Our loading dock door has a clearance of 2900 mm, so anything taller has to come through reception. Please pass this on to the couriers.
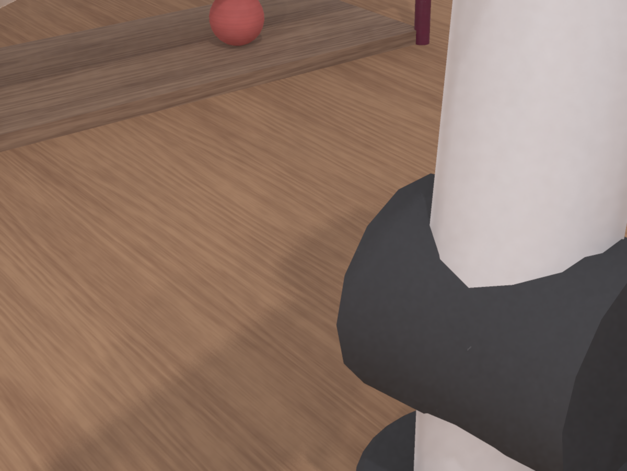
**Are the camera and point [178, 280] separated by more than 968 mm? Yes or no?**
no

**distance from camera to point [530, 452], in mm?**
approx. 415 mm

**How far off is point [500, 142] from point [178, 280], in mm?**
approx. 379 mm

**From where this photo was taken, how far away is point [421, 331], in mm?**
approx. 431 mm

